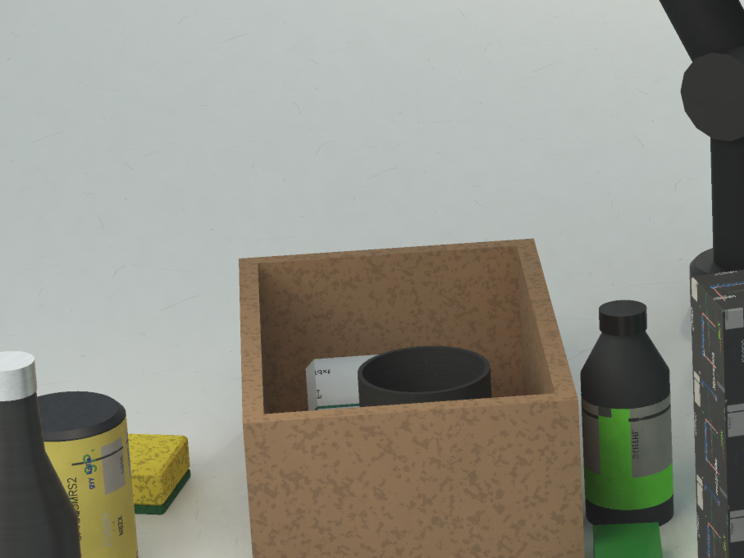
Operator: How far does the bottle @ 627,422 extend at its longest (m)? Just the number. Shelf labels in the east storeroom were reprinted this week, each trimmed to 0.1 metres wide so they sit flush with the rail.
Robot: 0.14
